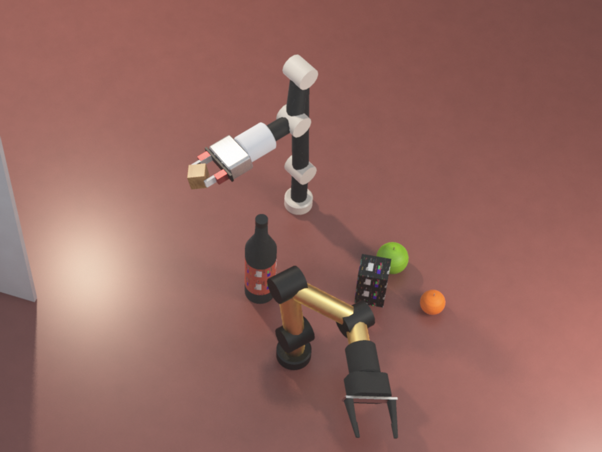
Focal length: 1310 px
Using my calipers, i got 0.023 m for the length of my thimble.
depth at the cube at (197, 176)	2.96 m.
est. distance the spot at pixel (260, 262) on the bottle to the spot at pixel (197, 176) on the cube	0.27 m.
